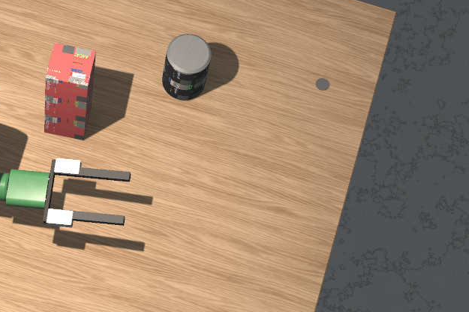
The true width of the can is 0.07 m.
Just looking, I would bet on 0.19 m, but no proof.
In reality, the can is 0.07 m wide.
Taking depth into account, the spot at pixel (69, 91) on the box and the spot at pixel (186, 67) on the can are 0.22 m apart.
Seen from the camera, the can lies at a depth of 2.62 m.
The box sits 2.51 m from the camera.
